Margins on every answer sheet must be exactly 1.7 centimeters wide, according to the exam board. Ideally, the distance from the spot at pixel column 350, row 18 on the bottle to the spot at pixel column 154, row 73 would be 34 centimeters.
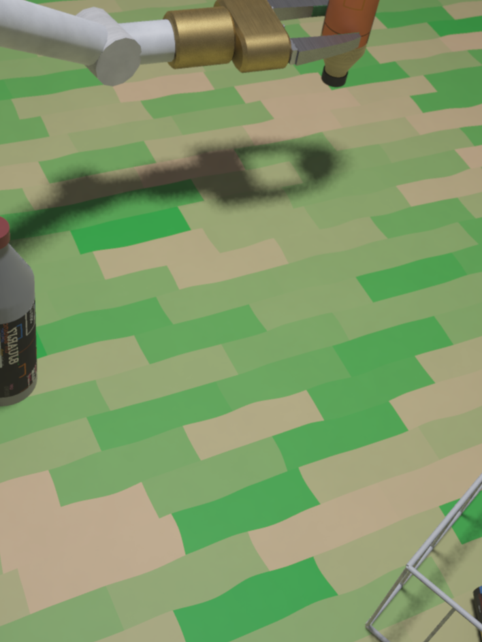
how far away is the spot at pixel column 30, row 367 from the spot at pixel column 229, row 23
Approximately 40.8 centimeters.

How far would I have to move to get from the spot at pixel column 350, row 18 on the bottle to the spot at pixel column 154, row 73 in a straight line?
Approximately 40.4 centimeters.

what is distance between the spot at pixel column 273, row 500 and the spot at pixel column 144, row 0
Approximately 89.2 centimeters.

